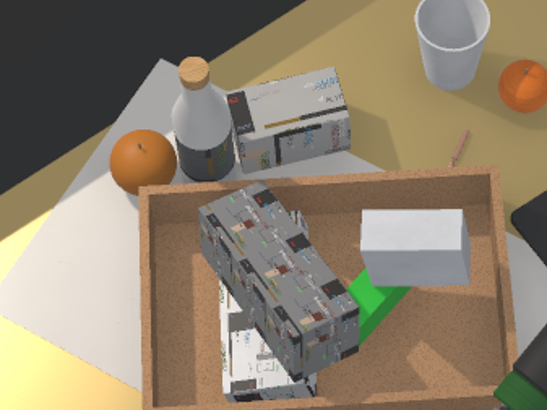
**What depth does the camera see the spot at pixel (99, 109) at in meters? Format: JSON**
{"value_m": 2.71}

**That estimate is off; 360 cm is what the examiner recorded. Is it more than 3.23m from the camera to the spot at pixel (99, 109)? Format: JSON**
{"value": true}

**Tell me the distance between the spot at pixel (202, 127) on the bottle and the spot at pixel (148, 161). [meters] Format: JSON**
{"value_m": 0.15}

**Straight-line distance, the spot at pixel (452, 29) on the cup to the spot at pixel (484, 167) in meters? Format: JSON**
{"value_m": 0.27}

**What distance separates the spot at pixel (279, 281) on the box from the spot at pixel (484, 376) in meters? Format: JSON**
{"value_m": 0.33}

